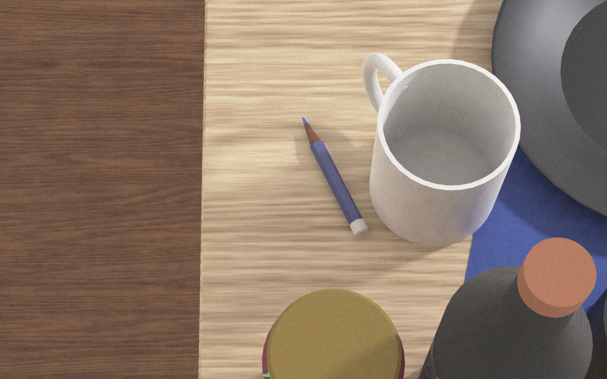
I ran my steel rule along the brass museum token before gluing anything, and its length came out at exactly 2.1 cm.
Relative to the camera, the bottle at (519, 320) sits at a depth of 54.9 cm.
